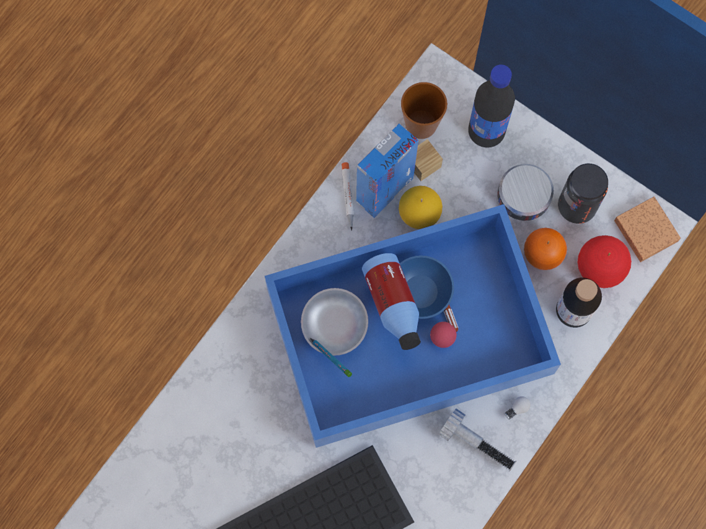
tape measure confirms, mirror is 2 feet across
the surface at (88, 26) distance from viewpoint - 11.3 feet.
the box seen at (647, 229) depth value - 7.7 feet.
